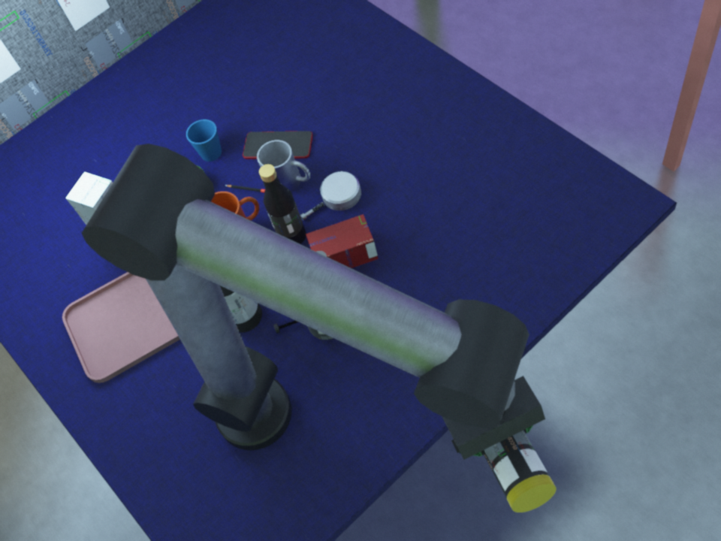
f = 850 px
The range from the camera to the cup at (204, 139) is 195.7cm.
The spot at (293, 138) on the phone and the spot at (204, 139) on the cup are 20.7cm apart.
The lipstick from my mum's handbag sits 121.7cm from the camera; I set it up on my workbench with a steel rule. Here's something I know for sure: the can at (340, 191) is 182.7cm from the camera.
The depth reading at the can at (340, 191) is 182.7cm.
